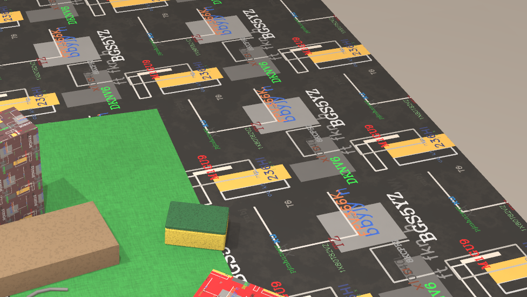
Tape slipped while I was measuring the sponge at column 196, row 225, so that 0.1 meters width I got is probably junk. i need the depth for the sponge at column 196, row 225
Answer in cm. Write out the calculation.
True size ~ 8.6 cm
Opposite edges: (166, 222), (226, 229)
Size in the image = sqrt((226 - 166)**2 + (229 - 222)**2) = 60 px
Focal length ~ 940 px
Depth = focal length * true size / size in the image = 940 * 8.6 / 60 = 134.7 cm
